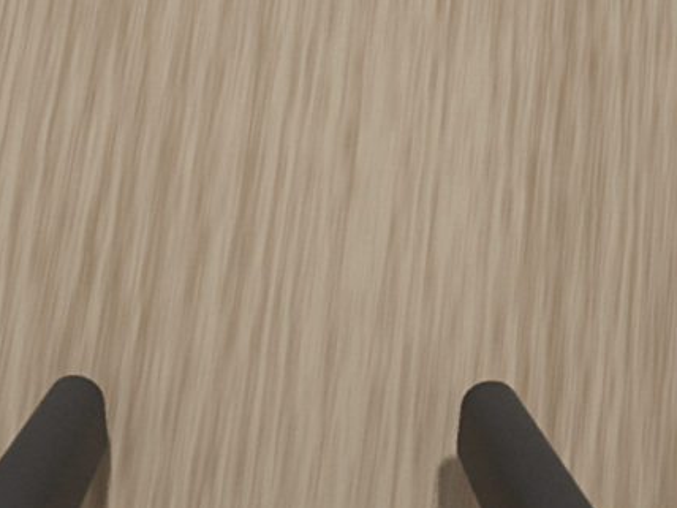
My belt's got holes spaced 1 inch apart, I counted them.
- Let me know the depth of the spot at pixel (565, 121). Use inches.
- 6.3 inches
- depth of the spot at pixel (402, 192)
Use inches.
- 5.9 inches
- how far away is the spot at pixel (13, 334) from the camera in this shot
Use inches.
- 5.1 inches
